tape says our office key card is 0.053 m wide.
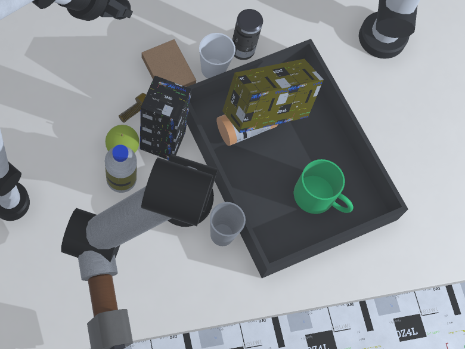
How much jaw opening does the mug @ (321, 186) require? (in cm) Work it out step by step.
Depth ≈ 166.6 cm
Edge pixels: (295, 187), (344, 185)
Apparent span = √((344 − 295)² + (187 − 185)²) = 49 px
Focal length ≈ 860 px
Actual span = depth × apparent span ÷ focal length = 166.6 × 49 ÷ 860 = 9.5 cm
